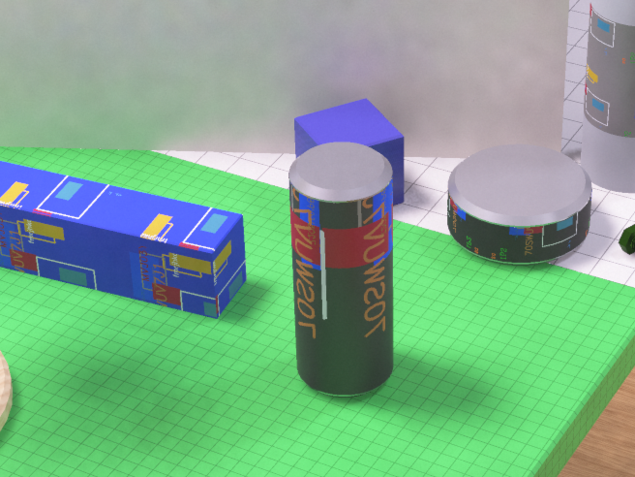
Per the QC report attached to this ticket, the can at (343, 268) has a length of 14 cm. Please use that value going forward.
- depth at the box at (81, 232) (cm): 117
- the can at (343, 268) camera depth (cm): 106
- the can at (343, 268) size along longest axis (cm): 14
